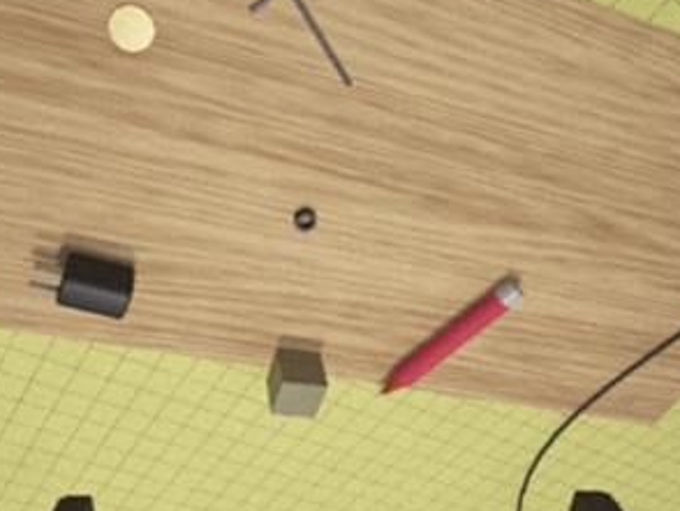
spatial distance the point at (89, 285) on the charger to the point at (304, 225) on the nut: 13 centimetres
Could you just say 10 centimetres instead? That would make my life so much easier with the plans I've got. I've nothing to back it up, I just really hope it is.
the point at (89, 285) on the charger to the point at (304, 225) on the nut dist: 13 centimetres
